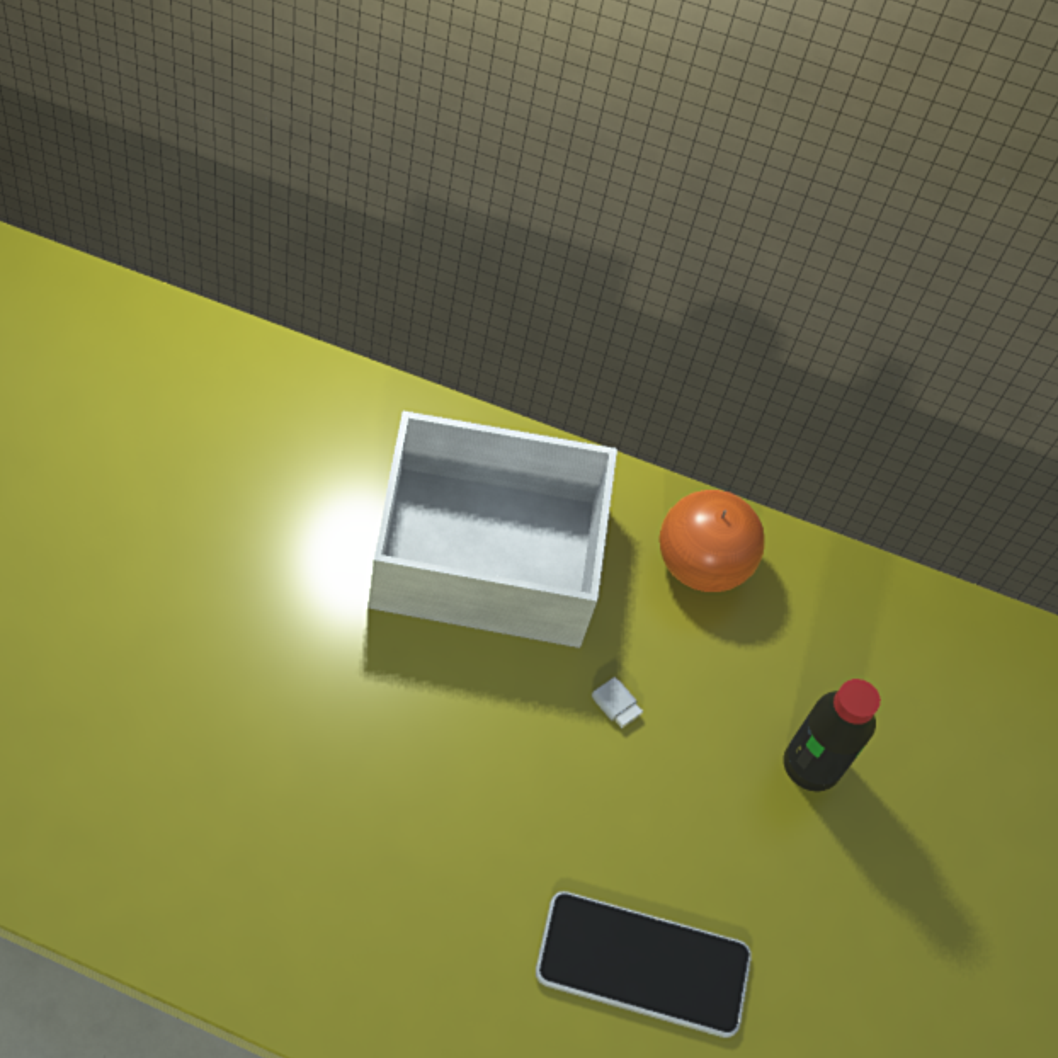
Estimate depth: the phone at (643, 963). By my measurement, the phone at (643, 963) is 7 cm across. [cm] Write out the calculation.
True span = 7.0 cm (as stated)
Endpoints: (632, 1009), (657, 919)
Span in the image = √((657 − 632)² + (1009 − 919)²) = 93 px
Focal length ≈ 1830 px
Depth = focal length × true span / span in the image = 1830 × 7.0 / 93 = 137.7 cm
